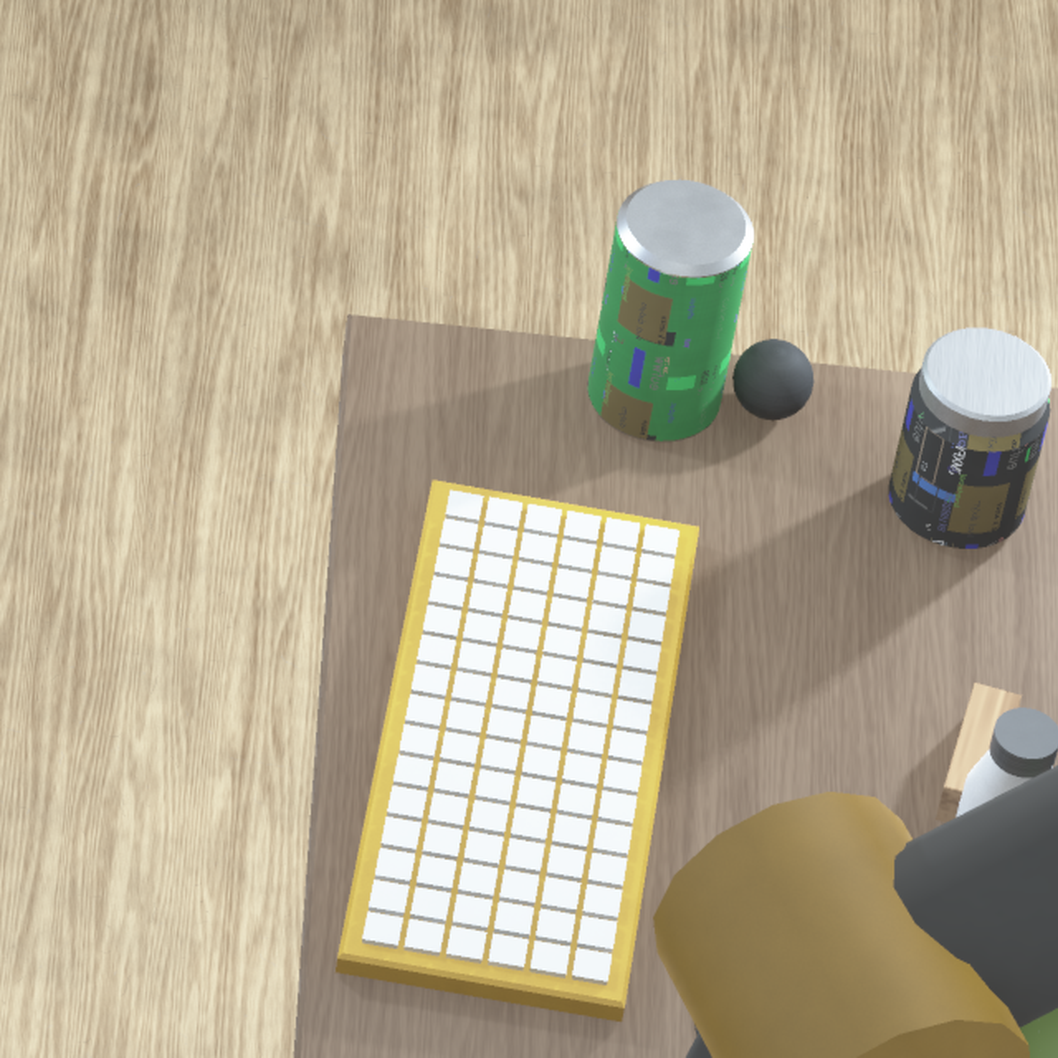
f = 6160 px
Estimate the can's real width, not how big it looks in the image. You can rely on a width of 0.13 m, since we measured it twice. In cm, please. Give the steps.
Physical size = 13.0 cm (from the question)
Answer: 13.0 cm
